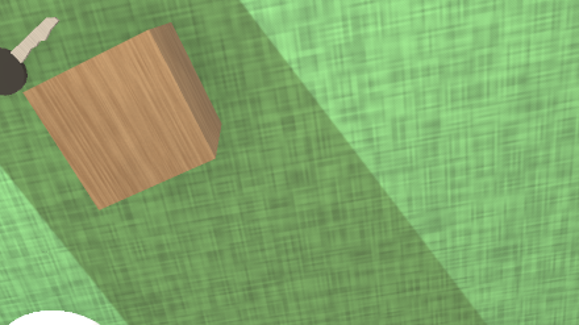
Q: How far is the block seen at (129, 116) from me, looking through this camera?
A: 0.168 meters from the camera.
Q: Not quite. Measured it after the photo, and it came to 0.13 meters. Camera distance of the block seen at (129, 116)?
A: According to the information above, 0.13 meters.
